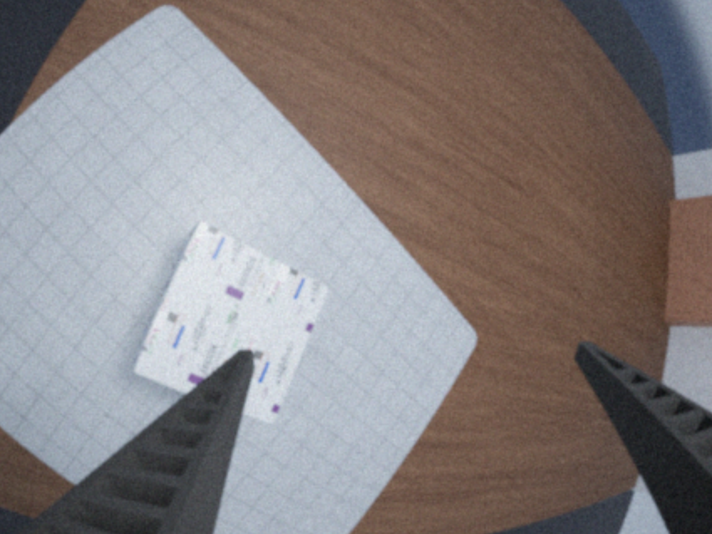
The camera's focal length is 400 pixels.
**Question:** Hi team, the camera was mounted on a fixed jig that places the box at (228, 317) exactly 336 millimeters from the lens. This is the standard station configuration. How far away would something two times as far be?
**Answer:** 672 millimeters.

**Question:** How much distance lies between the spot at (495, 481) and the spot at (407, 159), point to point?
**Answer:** 584 millimeters.

